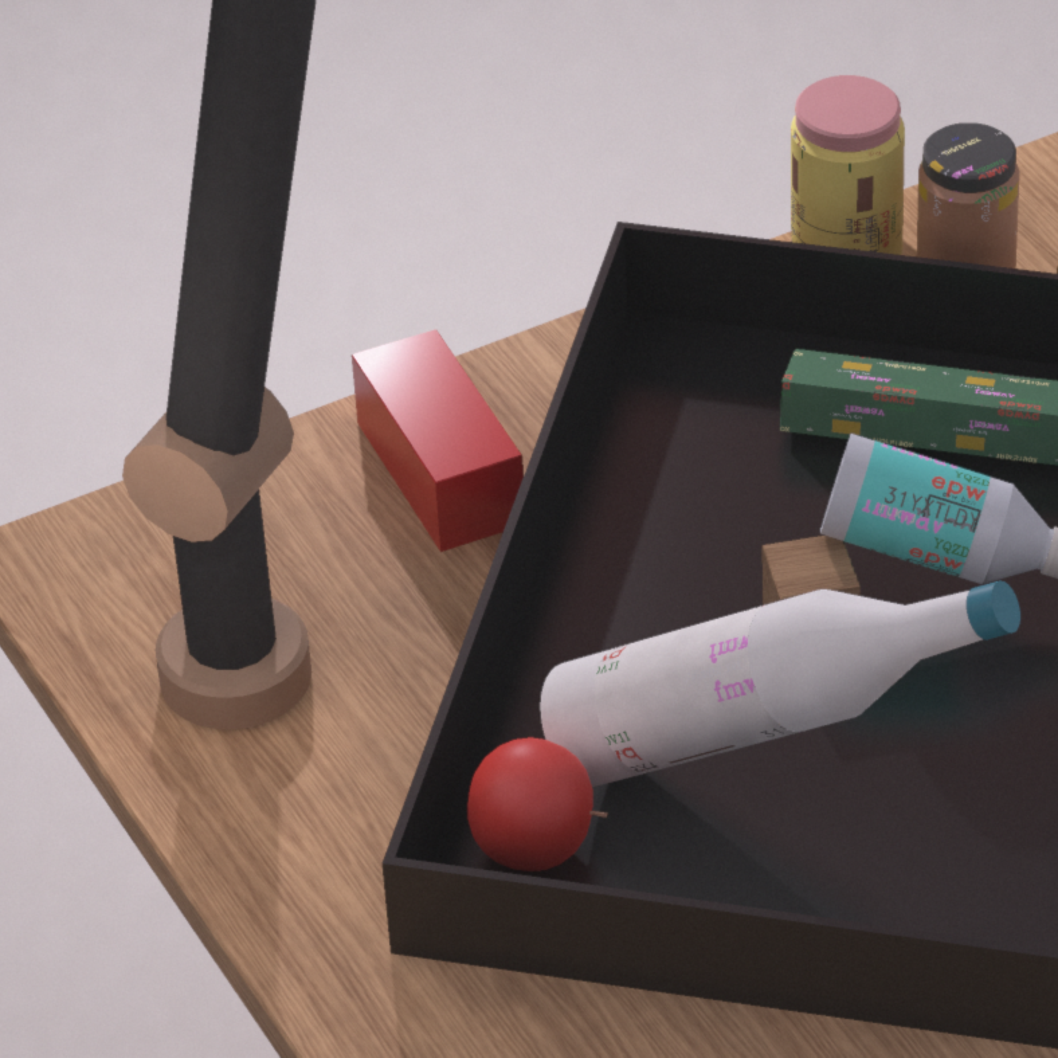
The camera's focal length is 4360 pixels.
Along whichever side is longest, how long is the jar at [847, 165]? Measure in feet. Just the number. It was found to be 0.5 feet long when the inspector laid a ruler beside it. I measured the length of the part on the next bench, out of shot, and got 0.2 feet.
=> 0.5
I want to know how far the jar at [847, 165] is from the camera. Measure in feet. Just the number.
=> 12.6
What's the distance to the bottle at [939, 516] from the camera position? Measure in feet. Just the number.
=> 11.5
